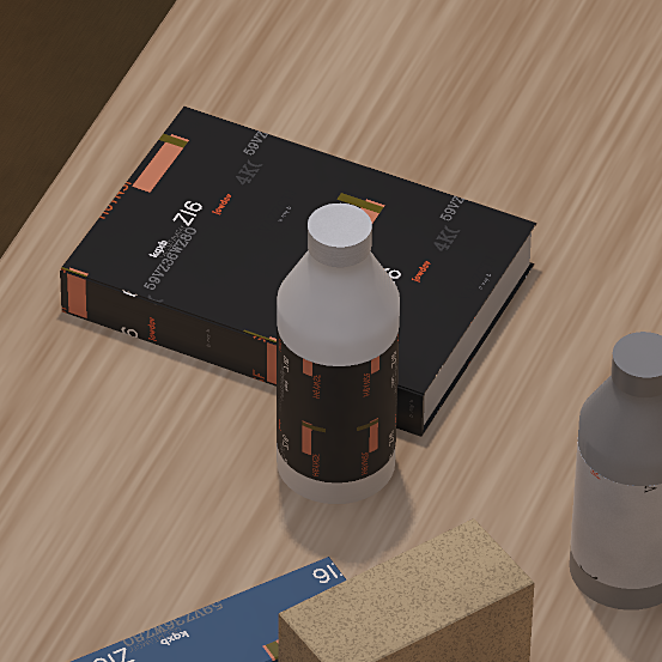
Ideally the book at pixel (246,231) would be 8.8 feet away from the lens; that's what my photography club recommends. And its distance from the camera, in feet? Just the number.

7.8

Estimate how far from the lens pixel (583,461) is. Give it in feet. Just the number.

7.1

